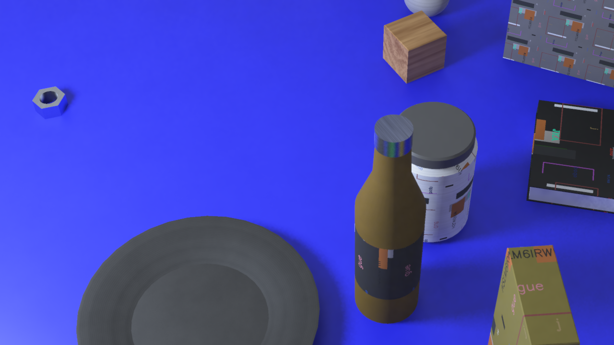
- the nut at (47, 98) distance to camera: 43.5 in.
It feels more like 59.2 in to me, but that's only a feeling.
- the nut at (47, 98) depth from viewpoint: 43.5 in.
